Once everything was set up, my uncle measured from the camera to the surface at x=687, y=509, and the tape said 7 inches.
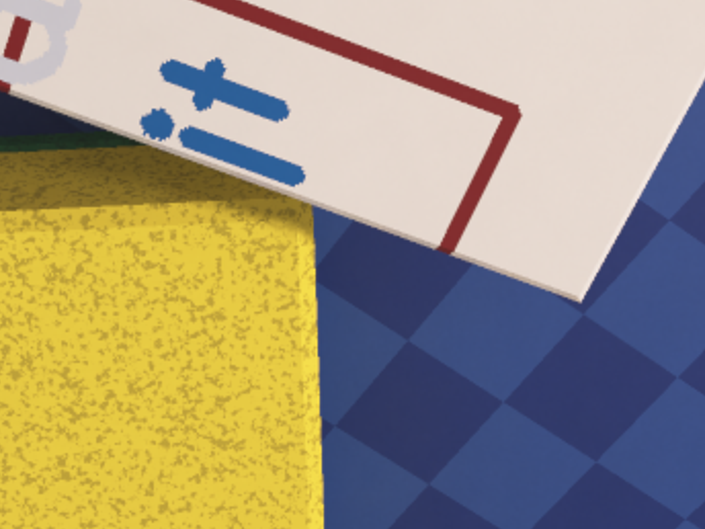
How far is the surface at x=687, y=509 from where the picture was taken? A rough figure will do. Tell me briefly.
I'll go with the given 7 inches.

